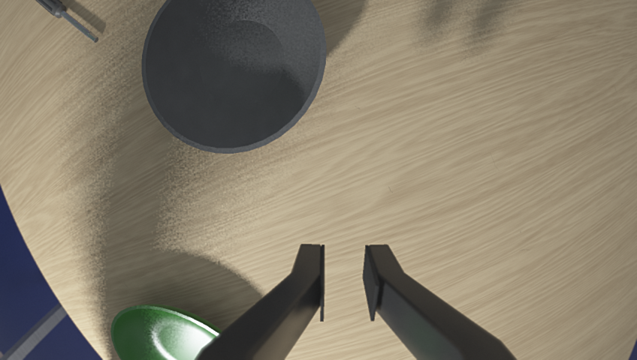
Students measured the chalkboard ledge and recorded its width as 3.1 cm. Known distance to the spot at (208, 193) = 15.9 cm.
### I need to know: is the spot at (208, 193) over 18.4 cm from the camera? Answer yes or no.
No

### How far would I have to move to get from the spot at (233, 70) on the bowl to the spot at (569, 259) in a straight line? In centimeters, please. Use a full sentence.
The straight-line distance between the spot at (233, 70) on the bowl and the spot at (569, 259) is 25.9 cm.

